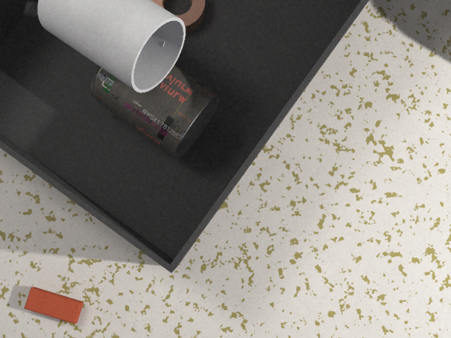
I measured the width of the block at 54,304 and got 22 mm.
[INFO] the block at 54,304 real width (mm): 22
